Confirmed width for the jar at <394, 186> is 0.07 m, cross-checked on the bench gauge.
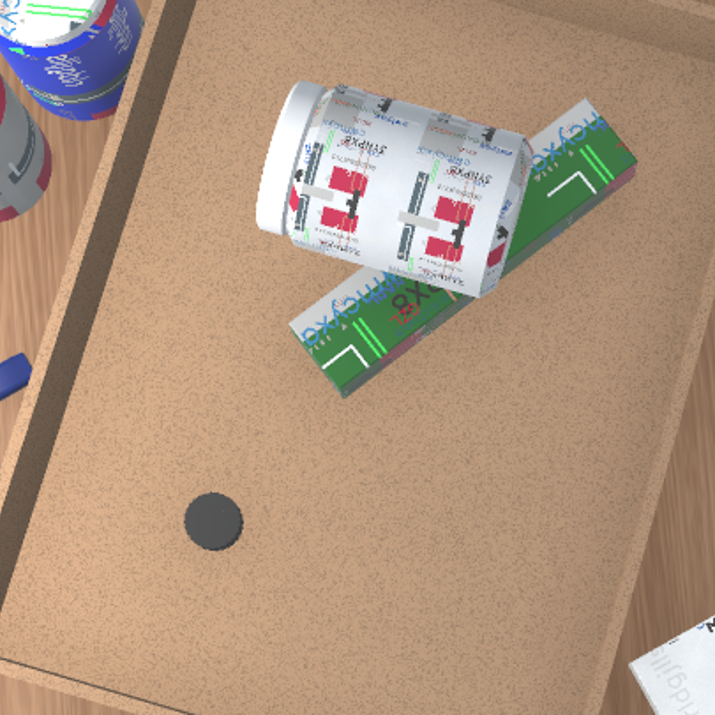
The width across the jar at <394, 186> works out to 0.07 m.
